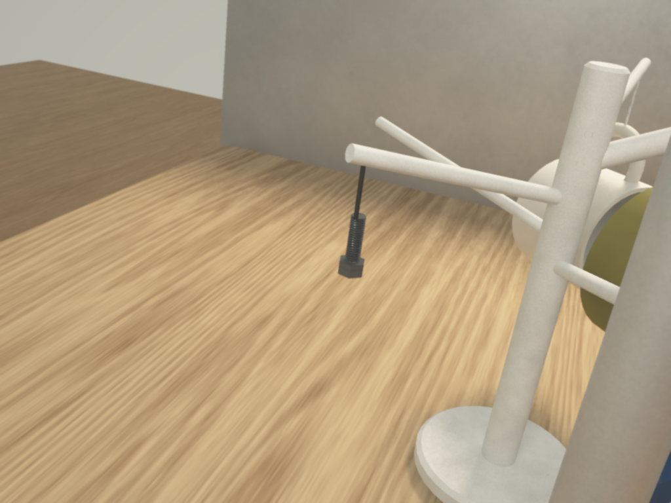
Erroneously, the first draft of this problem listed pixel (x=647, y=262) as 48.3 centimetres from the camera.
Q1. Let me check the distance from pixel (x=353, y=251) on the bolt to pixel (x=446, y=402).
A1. About 23.7 centimetres

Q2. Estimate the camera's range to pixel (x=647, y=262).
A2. About 12.7 centimetres

